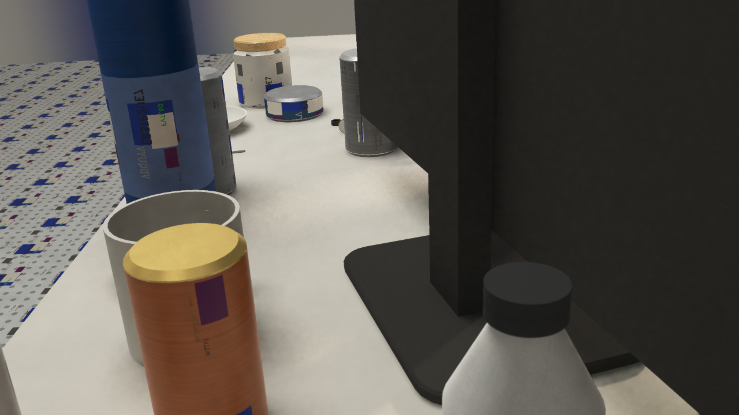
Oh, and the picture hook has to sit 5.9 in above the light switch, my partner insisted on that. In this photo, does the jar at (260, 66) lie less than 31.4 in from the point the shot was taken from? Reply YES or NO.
NO
